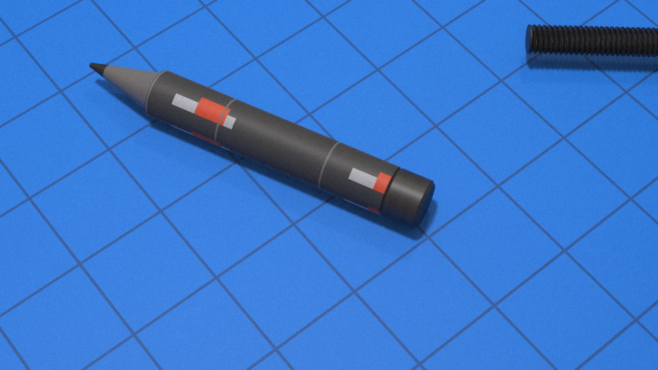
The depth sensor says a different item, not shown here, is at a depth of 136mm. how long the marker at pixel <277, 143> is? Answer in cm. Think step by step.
Depth ≈ 33.4 cm
Endpoints: (90, 62), (428, 207)
Size in the image = sqrt((428 - 90)^2 + (207 - 62)^2) = 368 px
Focal length ≈ 1080 px
Physical size = depth * size in the image / focal length = 33.4 * 368 / 1080 = 11.4 cm
